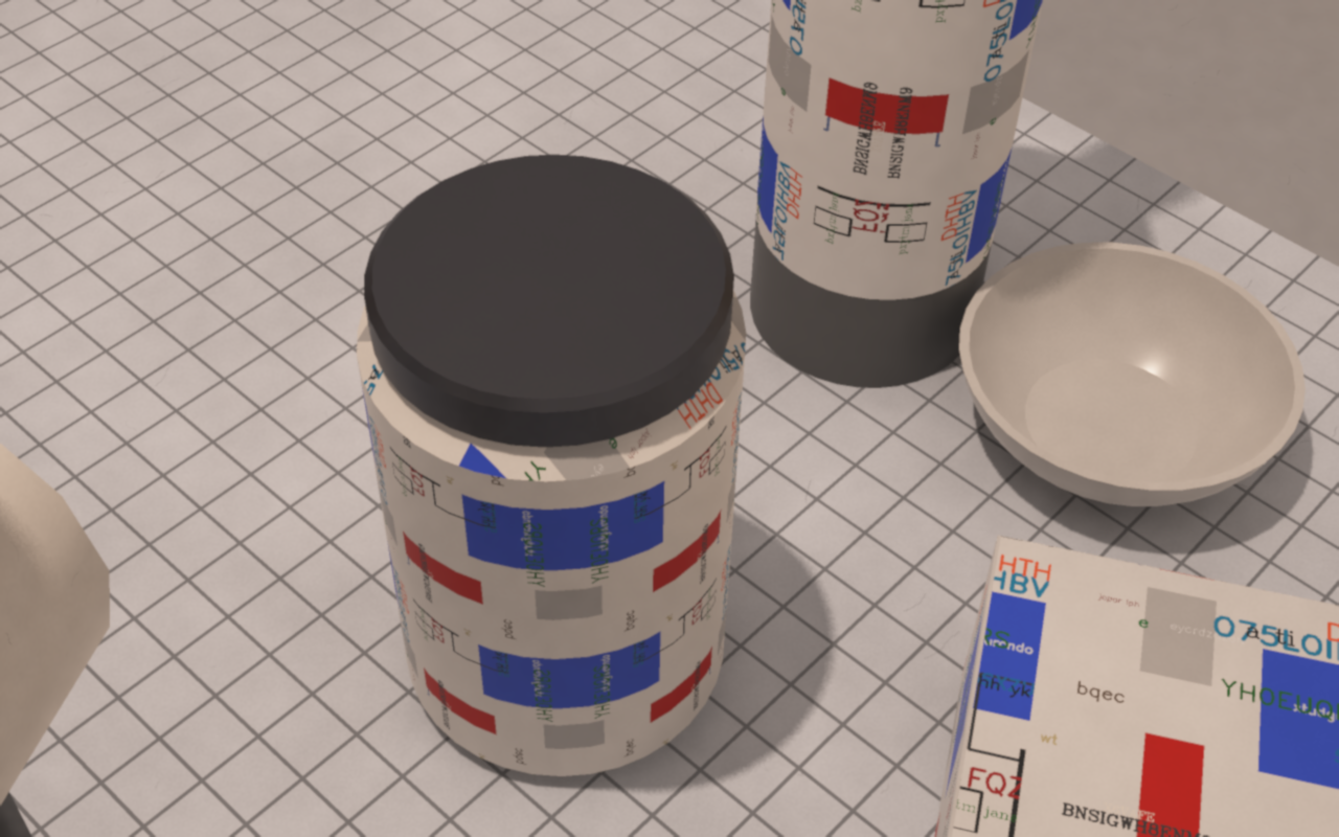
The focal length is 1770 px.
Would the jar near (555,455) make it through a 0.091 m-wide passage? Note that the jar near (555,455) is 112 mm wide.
no
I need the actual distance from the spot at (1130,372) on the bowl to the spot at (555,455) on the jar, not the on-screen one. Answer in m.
0.348 m
